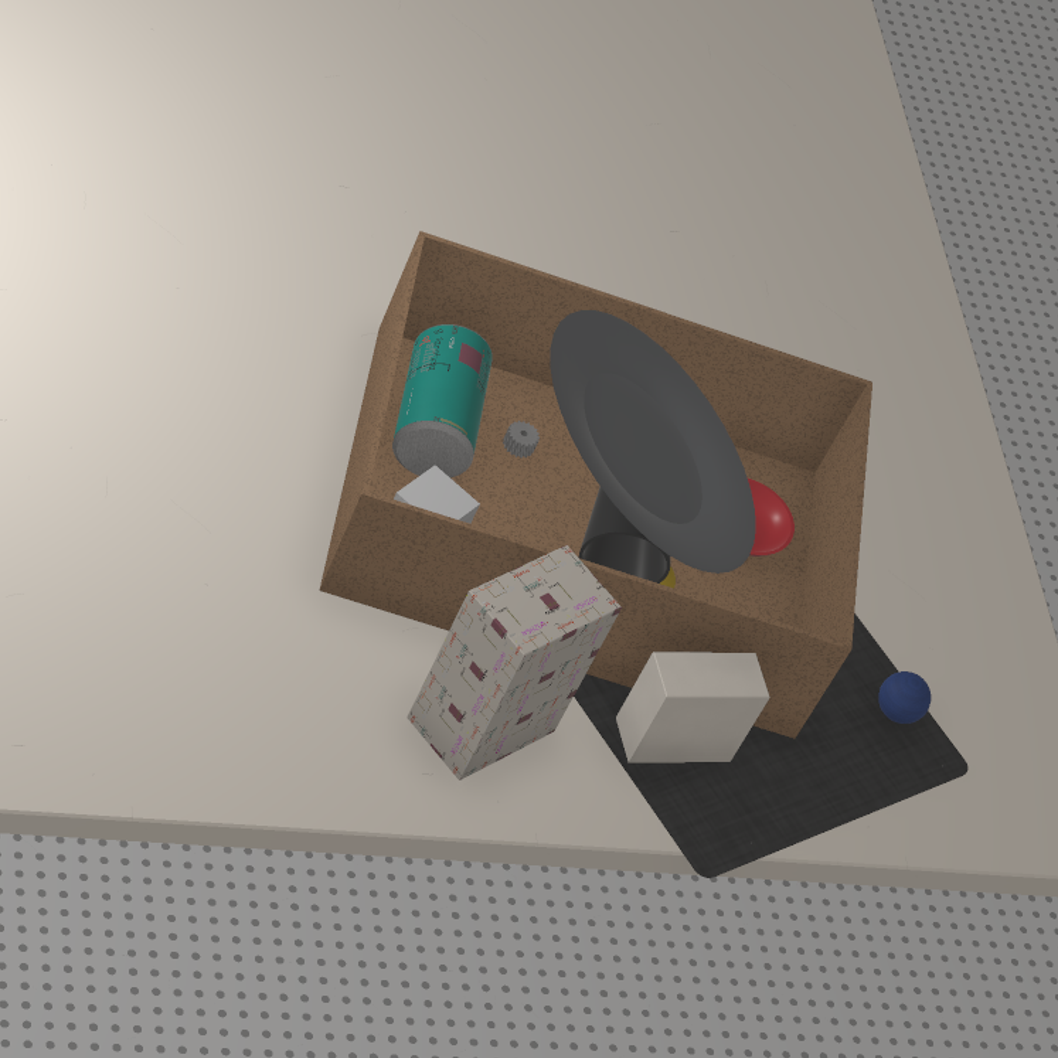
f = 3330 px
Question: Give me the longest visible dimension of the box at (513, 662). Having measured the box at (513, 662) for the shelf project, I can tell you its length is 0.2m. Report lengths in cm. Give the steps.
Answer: True size = 20.0 cm, as given
So the length is 20.0 cm.
